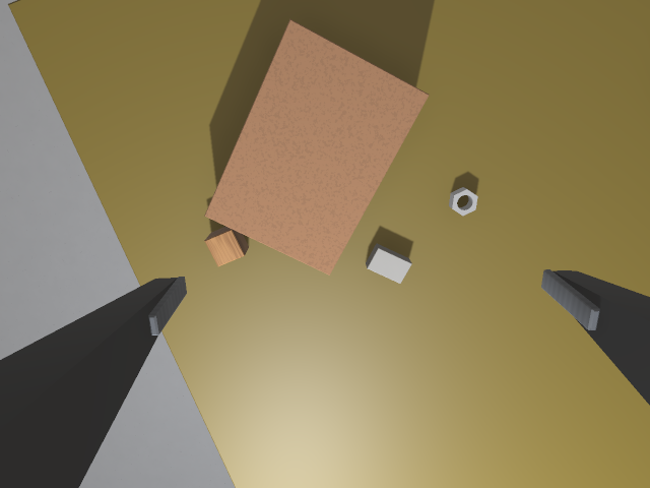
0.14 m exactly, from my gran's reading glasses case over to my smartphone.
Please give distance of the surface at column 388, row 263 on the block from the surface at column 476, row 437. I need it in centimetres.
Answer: 28.5
